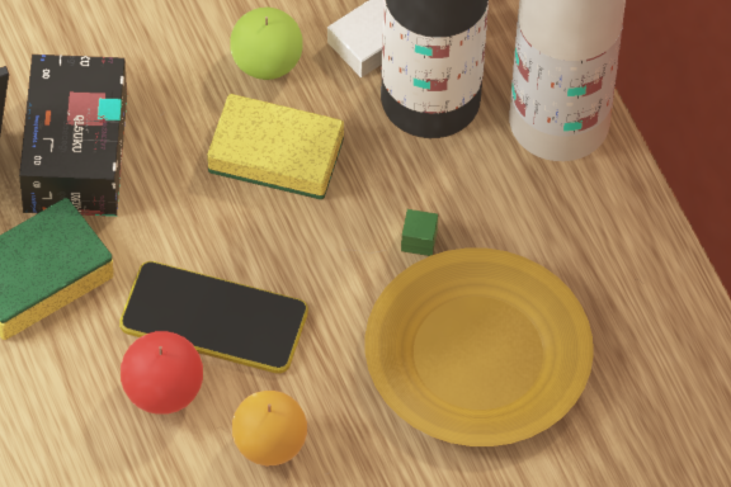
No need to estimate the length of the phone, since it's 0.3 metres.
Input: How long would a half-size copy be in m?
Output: Going by the figure you gave, it's 0.15 metres.
